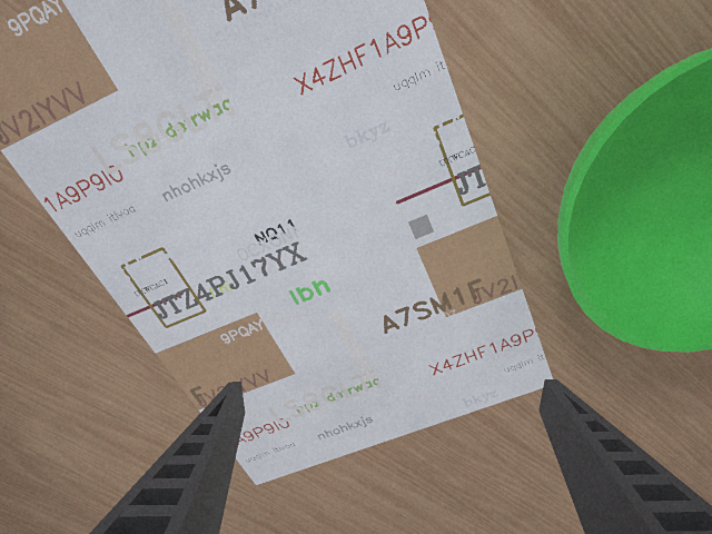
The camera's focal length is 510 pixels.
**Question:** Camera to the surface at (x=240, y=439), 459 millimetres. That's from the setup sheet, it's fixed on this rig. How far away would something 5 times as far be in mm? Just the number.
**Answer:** 2295

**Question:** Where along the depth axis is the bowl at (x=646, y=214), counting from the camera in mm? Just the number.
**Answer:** 363

